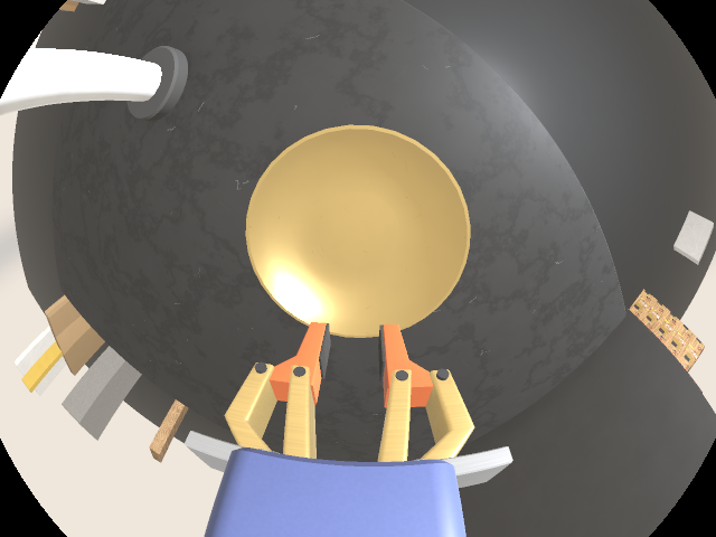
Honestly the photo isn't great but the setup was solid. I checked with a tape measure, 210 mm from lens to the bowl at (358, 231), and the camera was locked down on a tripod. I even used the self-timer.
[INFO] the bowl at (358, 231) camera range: 210 mm
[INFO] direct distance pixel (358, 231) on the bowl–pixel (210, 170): 152 mm
